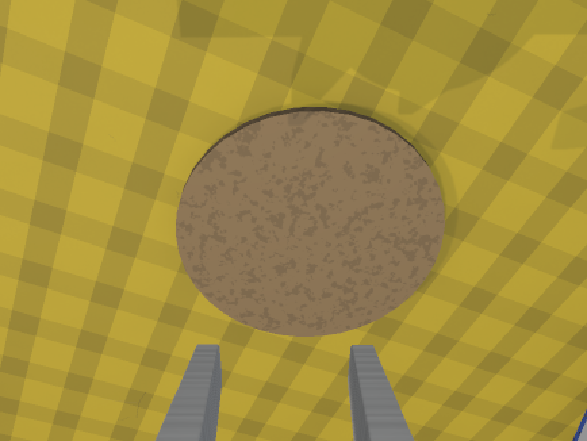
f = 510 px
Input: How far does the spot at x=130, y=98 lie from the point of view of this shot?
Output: roughly 15.3 cm
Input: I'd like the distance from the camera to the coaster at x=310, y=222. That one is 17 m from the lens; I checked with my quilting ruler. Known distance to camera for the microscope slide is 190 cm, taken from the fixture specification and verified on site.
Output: That 17 m doesn't fit this picture. I'd estimate 17.3 cm.
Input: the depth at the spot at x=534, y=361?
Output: roughly 21.8 cm
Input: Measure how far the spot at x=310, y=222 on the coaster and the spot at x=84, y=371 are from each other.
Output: roughly 11.9 cm
